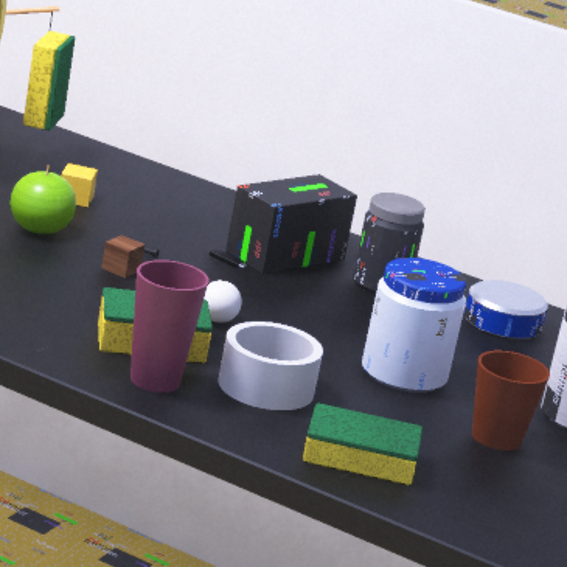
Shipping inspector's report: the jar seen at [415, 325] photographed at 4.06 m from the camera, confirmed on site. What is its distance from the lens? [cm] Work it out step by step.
Depth = 406.0 cm, as given
So the depth is 406.0 cm.
